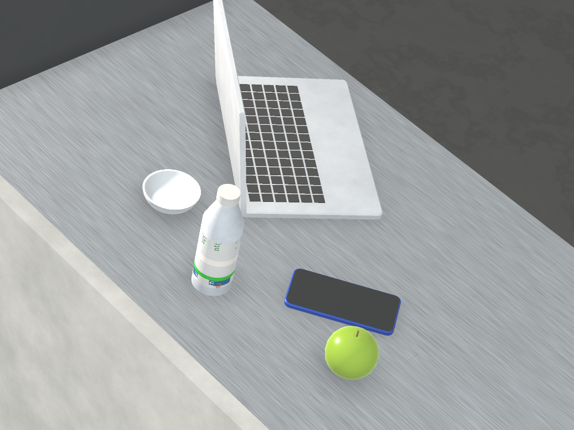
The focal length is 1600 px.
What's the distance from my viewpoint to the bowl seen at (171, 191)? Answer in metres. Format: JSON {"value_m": 2.28}
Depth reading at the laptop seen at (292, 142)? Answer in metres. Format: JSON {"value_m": 2.39}
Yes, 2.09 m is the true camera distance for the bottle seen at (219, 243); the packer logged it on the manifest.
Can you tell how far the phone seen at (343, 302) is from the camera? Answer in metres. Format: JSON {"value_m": 2.18}
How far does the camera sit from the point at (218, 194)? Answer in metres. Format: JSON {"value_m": 2.06}
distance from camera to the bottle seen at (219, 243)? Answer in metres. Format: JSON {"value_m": 2.09}
